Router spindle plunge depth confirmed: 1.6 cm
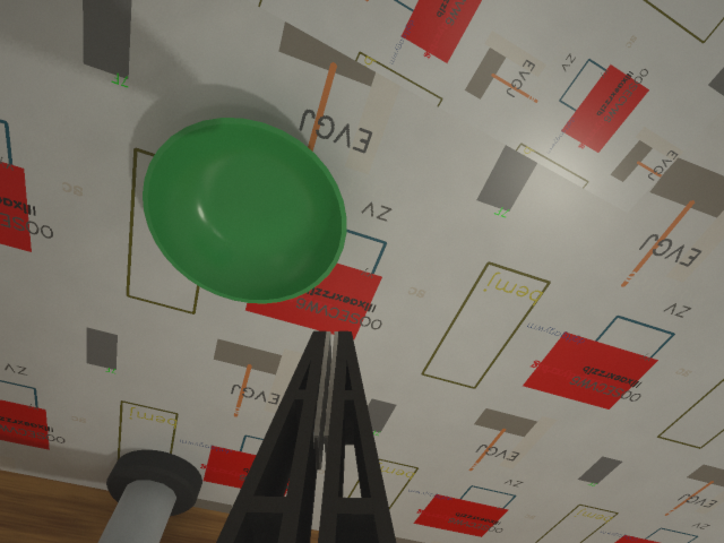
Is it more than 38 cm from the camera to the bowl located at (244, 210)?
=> nope
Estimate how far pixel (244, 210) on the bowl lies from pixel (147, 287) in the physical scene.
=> 10.6 cm
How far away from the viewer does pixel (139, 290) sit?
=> 31.2 cm
